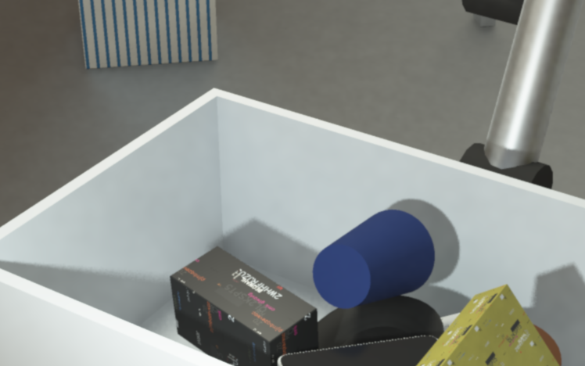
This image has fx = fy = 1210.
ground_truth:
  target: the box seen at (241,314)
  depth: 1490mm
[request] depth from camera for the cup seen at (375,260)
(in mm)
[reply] The camera is 1498mm from the cup seen at (375,260).
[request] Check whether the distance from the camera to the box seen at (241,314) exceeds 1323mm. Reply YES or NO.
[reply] YES.
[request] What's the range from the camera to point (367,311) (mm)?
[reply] Depth: 1635mm.
